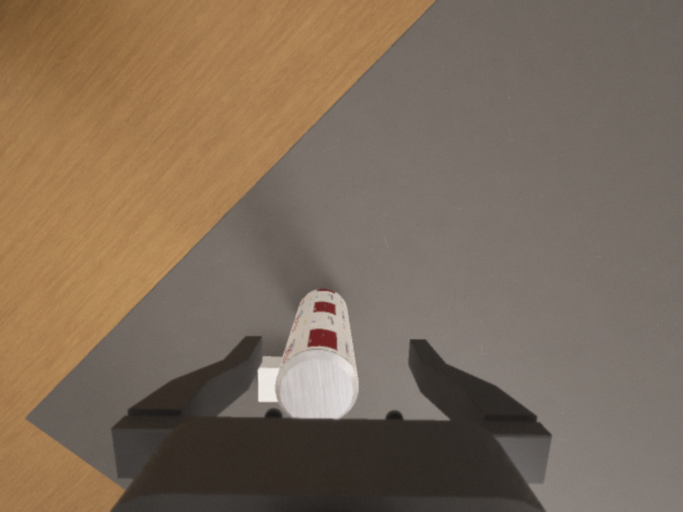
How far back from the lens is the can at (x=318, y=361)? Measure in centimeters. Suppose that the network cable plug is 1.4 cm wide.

17

